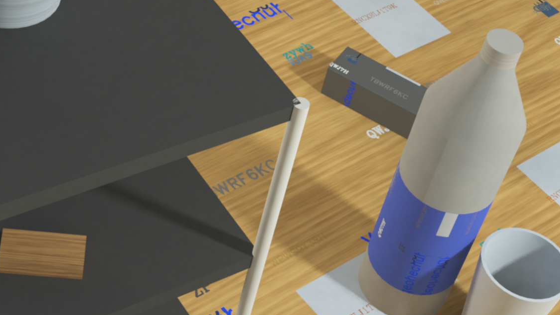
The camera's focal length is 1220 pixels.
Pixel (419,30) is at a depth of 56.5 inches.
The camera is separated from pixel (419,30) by 56.5 inches.
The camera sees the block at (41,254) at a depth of 29 inches.
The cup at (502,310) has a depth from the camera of 41.3 inches.
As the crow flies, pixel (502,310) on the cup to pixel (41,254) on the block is 18.3 inches.
